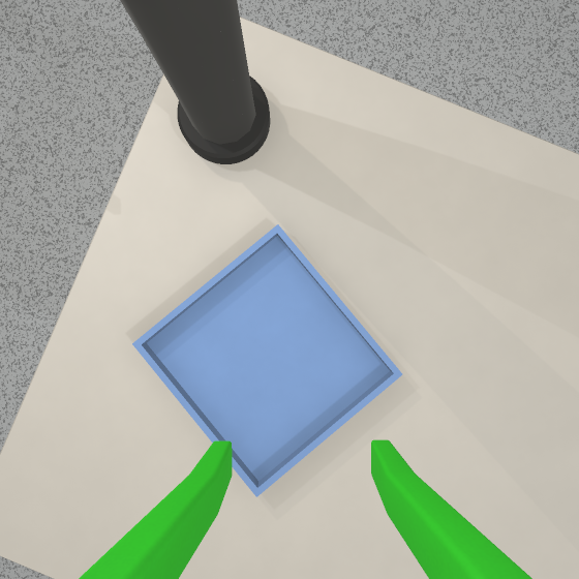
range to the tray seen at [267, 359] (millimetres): 387
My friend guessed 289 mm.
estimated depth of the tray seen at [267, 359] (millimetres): 387
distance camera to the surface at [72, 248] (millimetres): 1250
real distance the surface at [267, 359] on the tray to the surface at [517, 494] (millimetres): 281
